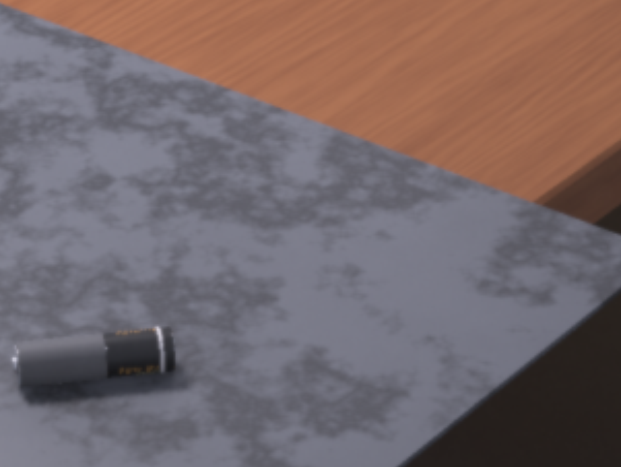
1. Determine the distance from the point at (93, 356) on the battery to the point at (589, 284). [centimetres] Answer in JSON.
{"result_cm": 17.2}
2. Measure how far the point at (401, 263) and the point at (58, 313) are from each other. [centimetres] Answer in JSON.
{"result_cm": 11.7}
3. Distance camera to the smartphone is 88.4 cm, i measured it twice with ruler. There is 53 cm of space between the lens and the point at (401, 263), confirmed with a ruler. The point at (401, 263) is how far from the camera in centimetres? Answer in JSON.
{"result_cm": 53}
